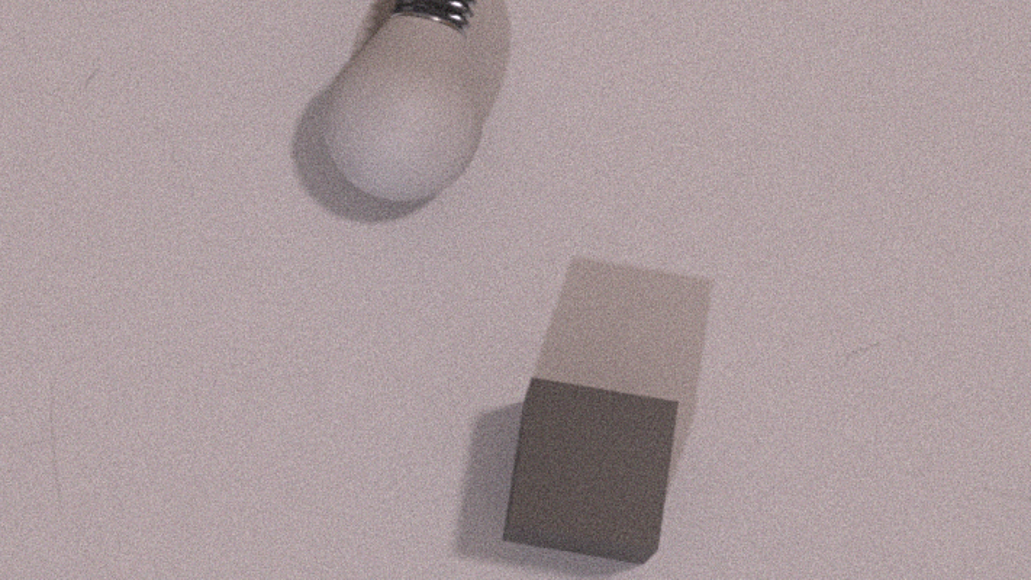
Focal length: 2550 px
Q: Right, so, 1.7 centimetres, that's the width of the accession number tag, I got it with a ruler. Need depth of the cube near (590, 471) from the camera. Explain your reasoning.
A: Real span ≈ 2.9 cm
Edges: (515, 458), (665, 483)
Apparent span = √((665 - 515)² + (483 - 458)²) = 152 px
Depth = focal length × real span / apparent span = 2550 × 2.9 / 152 = 48.7 cm
